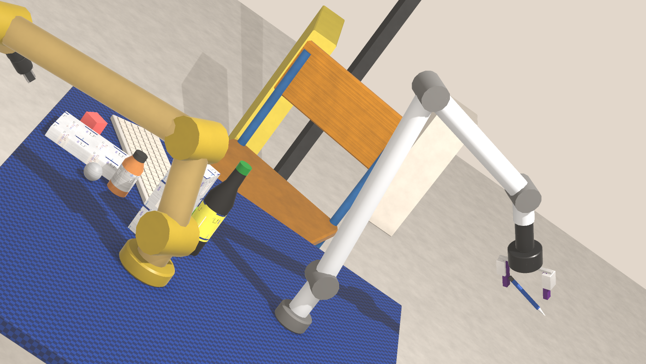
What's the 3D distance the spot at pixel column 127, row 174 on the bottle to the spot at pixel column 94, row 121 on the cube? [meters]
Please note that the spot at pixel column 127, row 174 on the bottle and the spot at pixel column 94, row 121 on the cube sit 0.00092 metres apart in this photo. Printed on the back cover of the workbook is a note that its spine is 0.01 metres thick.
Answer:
I think there's been a mix-up: it looks like 0.23 metres, not 0.00092 metres.
